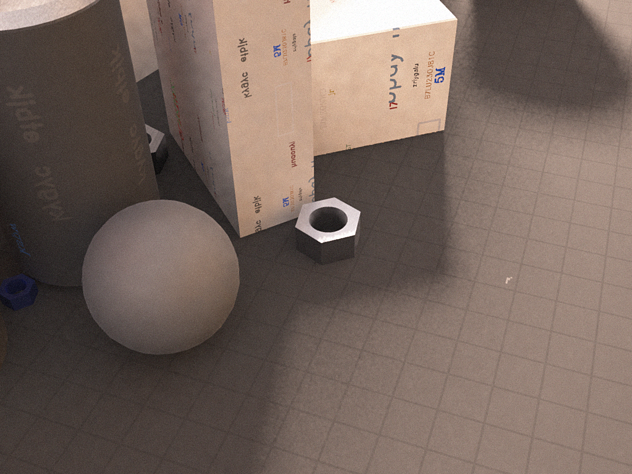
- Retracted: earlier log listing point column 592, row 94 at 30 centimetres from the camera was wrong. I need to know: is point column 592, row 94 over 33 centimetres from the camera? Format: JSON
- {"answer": true}
